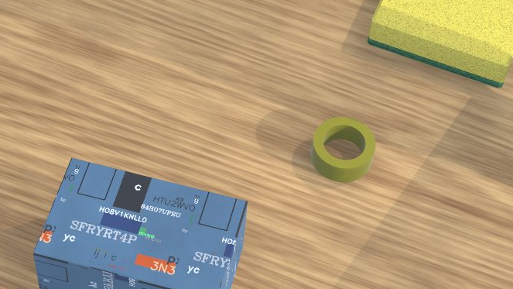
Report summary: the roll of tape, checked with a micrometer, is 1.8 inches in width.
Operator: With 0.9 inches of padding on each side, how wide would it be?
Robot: 3.6 inches
